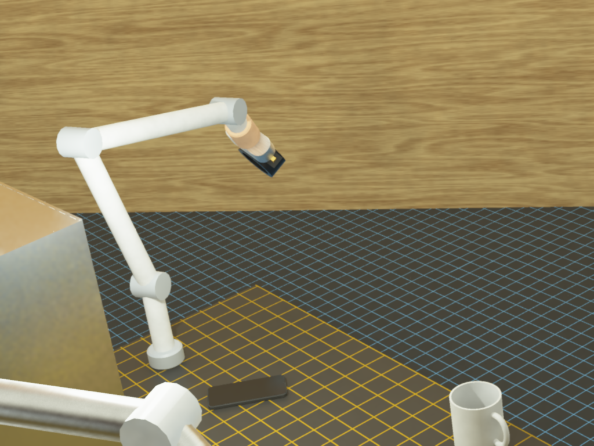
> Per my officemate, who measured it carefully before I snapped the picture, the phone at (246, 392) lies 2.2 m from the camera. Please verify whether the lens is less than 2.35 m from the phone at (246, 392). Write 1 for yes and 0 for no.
1
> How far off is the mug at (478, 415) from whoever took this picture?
1.91 m.
